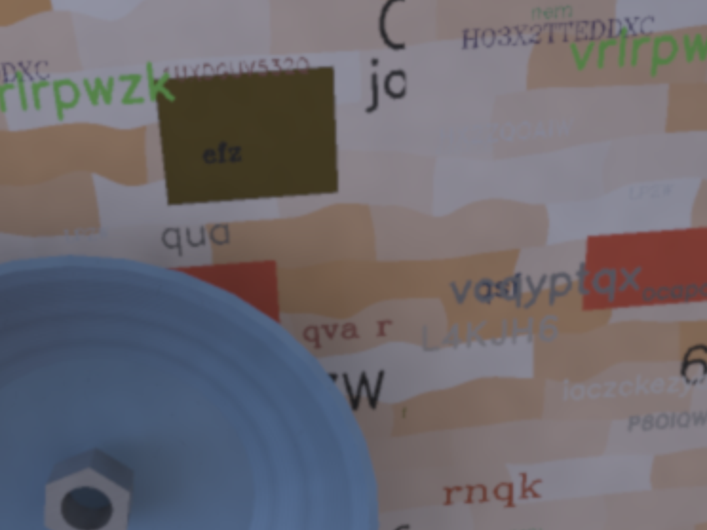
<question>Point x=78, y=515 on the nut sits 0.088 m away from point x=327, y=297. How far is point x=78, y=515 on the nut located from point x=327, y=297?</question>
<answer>0.088 m</answer>
